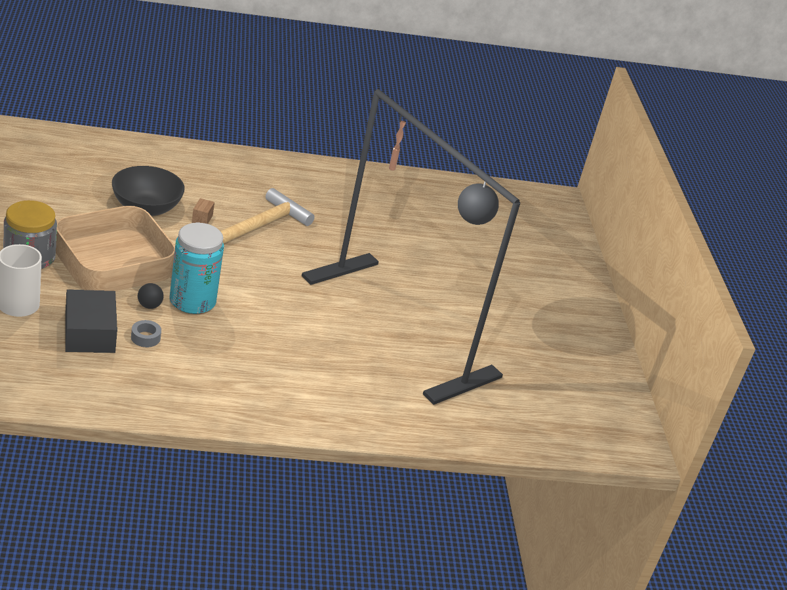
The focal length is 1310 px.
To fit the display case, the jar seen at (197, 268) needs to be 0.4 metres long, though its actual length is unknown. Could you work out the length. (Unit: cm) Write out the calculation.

Distance from the camera ≈ 226.1 cm
Opposite edges: (191, 312), (202, 223)
Size in the image = √((202 − 191)² + (312 − 223)²) = 90 px
Physical size = distance from the camera × size in the image / focal length = 226.1 × 90 / 1310 = 15.5 cm
